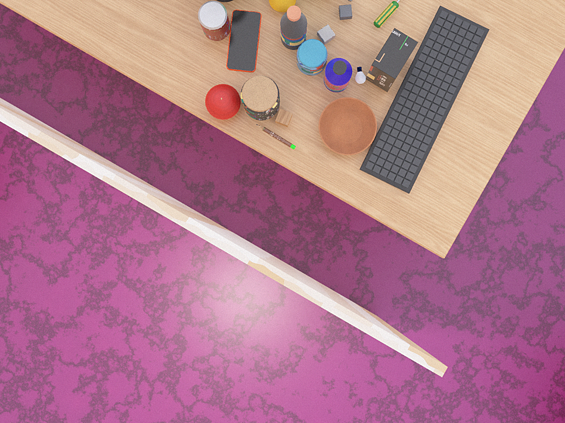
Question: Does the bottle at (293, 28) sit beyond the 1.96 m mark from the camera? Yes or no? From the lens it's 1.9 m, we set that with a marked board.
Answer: No

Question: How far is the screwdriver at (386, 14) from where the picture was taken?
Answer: ~2.04 m

